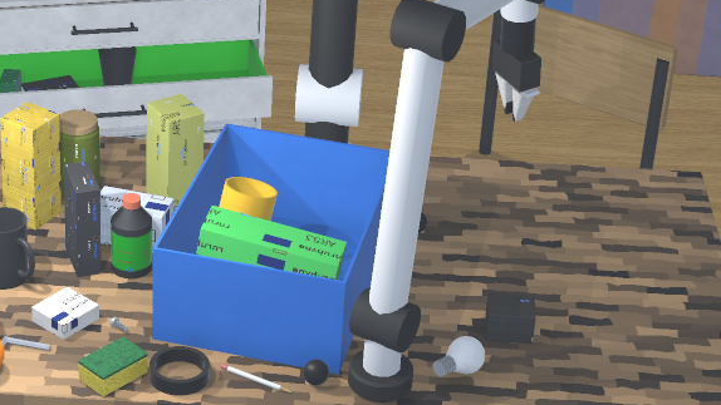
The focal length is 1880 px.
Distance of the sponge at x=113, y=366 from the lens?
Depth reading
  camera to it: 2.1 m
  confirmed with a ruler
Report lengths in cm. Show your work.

Depth = 210.0 cm (from the question)
Answer: 210.0 cm
